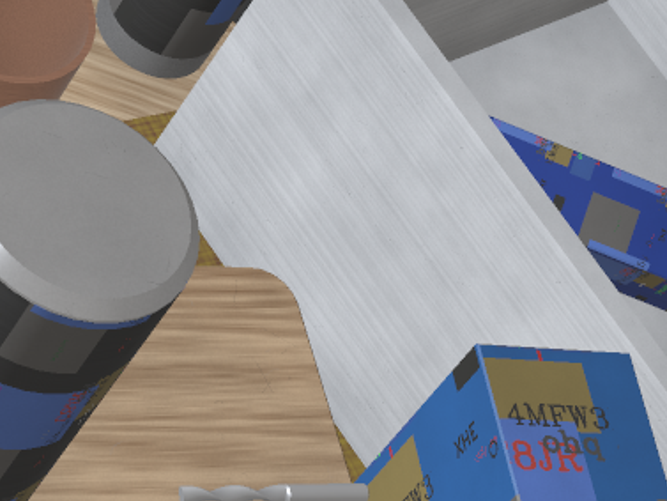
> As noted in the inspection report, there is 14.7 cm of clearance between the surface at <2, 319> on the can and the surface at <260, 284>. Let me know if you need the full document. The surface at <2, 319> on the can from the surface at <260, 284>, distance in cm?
14.7cm
